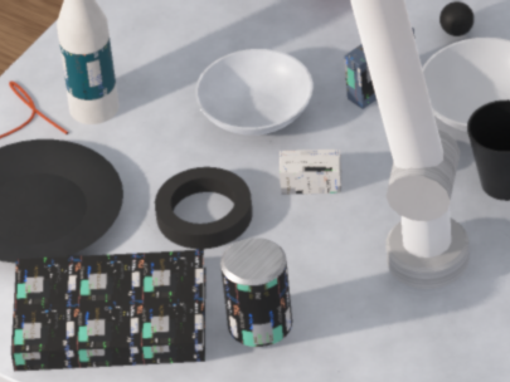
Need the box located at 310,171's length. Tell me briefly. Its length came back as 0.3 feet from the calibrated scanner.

0.3 feet end to end.

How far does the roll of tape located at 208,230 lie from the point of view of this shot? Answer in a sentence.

The depth is 18.4 feet.

